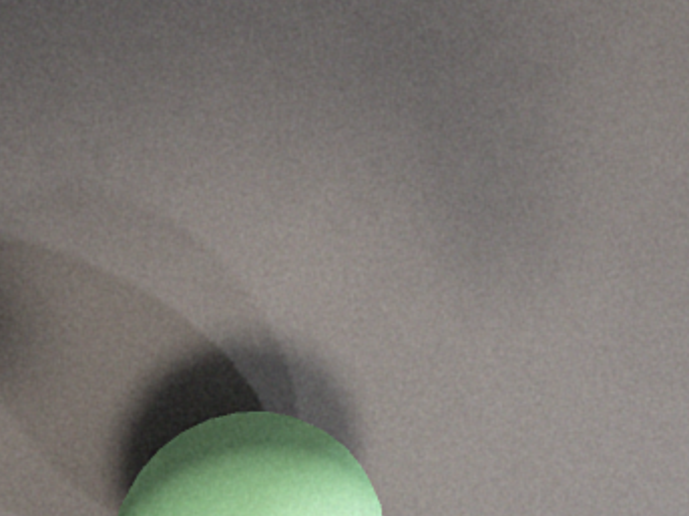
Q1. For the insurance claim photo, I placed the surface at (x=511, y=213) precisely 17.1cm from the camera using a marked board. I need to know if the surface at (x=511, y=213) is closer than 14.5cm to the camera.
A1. no

